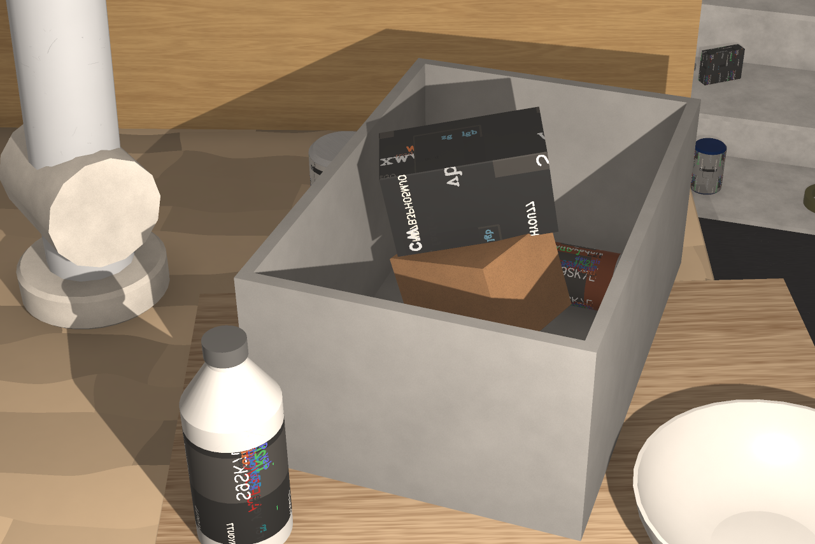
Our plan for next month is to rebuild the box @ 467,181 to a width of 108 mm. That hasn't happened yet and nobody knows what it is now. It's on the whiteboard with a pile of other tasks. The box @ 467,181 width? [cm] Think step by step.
Distance from the camera ≈ 103.4 cm
Endpoints: (383, 196), (549, 168)
Apparent size = sqrt((549 - 383)^2 + (196 - 168)^2) = 168 px
Focal length ≈ 1330 px
Actual size = distance from the camera * apparent size / focal length = 103.4 * 168 / 1330 = 13.1 cm
